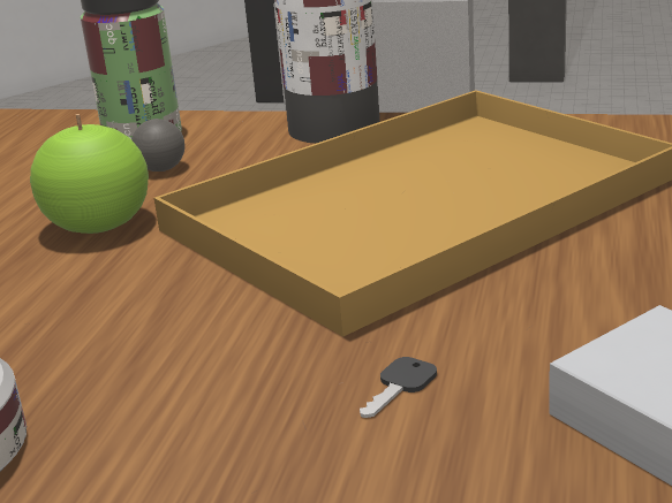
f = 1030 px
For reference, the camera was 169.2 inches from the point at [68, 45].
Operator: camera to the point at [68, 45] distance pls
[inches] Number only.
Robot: 169.2
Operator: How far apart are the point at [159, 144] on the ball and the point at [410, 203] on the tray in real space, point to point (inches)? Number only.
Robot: 8.9
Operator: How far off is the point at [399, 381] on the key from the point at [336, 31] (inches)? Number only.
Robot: 16.2
